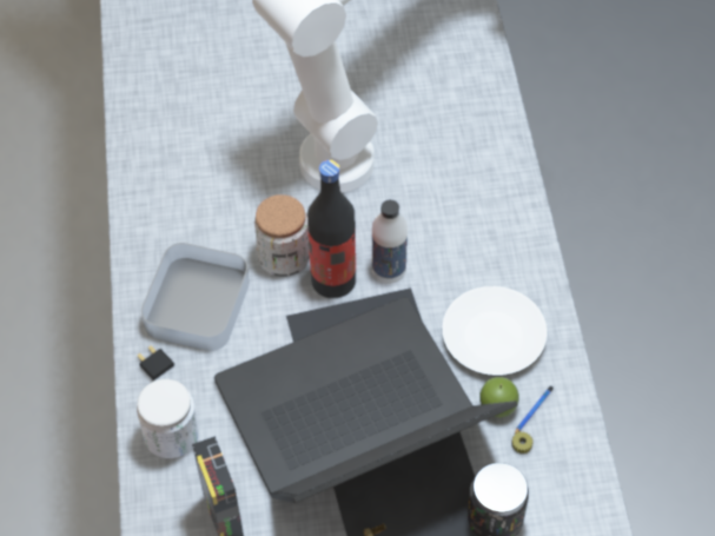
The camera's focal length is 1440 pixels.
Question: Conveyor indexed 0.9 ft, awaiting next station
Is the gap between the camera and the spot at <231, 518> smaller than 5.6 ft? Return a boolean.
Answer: false

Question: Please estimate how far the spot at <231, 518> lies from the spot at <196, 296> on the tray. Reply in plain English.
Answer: Taking depth into account, the spot at <196, 296> on the tray and the spot at <231, 518> are 1.5 ft apart.

